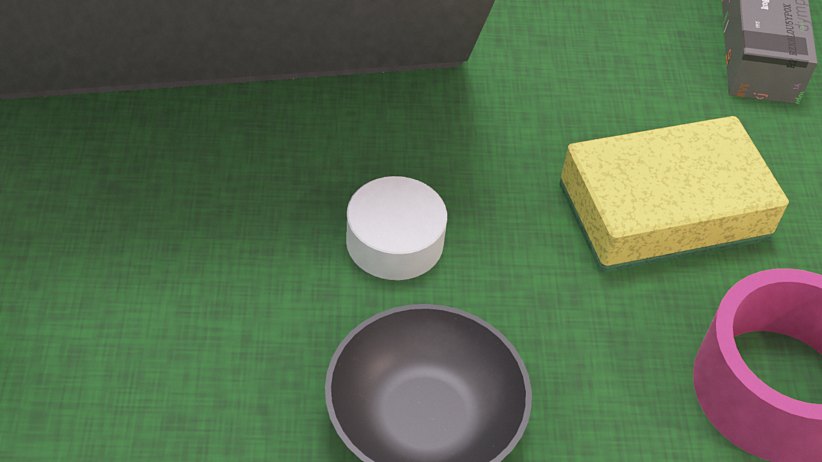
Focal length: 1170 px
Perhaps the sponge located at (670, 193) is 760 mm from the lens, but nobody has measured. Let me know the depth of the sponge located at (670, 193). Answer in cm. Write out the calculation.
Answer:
Actual size ~ 8.0 cm
Opposite edges: (661, 128), (686, 256)
Size in the image = sqrt((686 - 661)**2 + (256 - 128)**2) = 130 px
Distance from the camera = focal length * actual size / size in the image = 1170 * 8.0 / 130 = 72.0 cm
